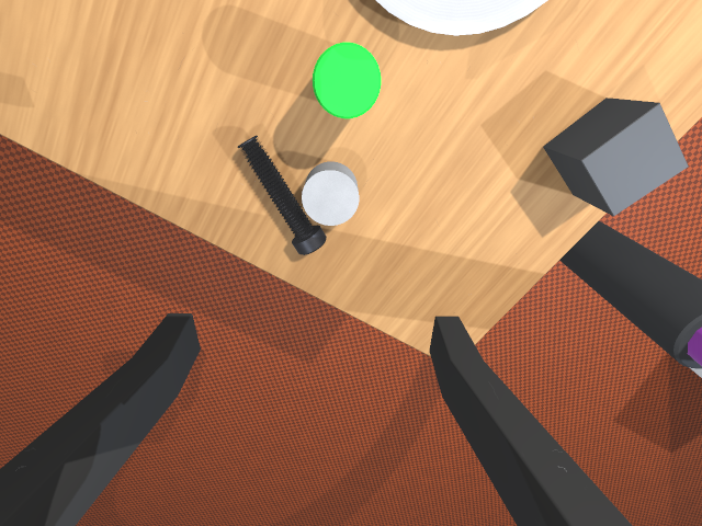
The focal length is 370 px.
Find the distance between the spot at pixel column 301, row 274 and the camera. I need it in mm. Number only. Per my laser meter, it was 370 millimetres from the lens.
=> 370
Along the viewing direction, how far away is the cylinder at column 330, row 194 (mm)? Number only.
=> 301
